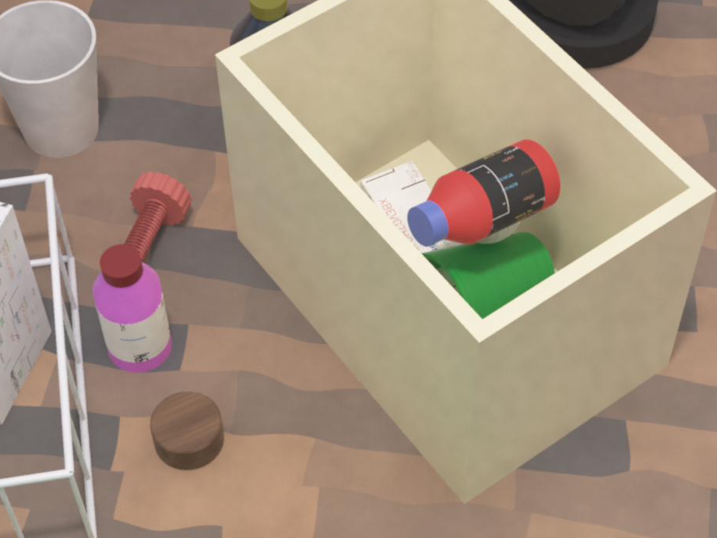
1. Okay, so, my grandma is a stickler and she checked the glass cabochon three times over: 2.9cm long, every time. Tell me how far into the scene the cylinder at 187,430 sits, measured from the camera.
117.8cm.
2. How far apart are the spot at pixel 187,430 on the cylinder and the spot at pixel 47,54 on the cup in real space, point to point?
37.7cm.
